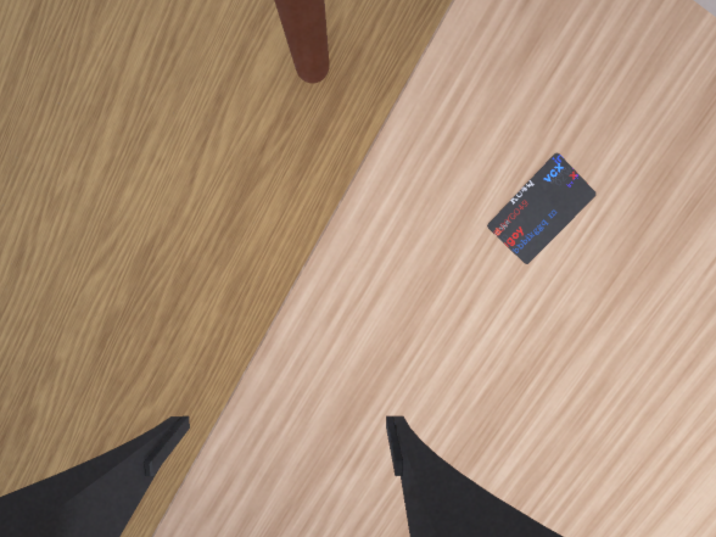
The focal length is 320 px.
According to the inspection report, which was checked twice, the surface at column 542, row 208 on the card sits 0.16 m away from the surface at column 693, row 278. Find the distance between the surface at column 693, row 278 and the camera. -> 0.308 m
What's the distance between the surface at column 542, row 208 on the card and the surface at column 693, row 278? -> 0.16 m
